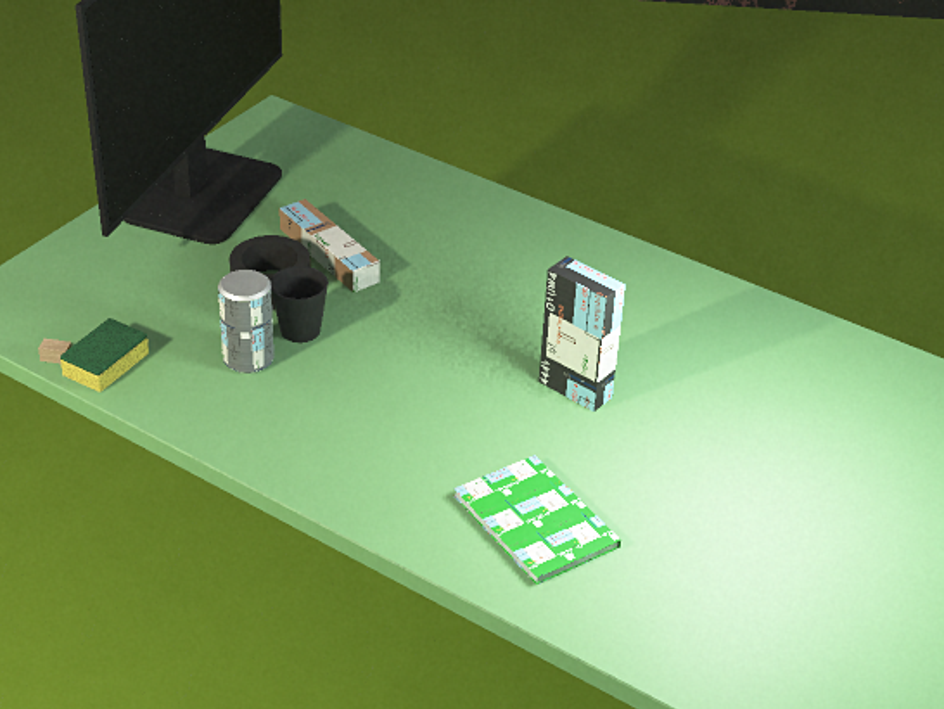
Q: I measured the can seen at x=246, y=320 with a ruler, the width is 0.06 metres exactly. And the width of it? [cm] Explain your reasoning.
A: Physical size = 6.0 cm (as stated)
So the width is 6.0 cm.
